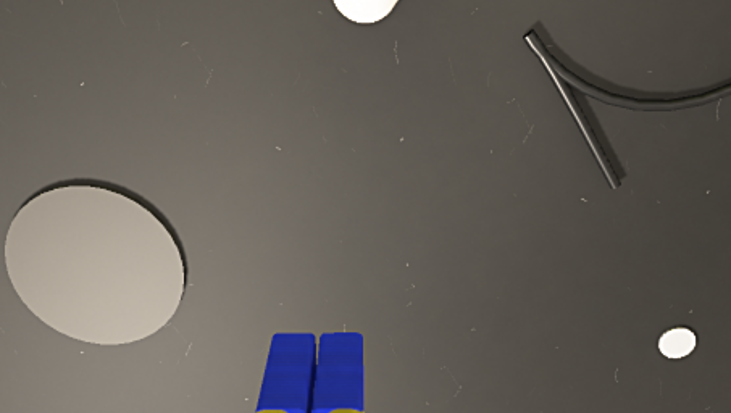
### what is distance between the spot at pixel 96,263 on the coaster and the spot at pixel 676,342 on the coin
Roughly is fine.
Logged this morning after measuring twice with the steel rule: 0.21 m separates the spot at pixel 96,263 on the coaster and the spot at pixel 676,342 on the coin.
0.21 m

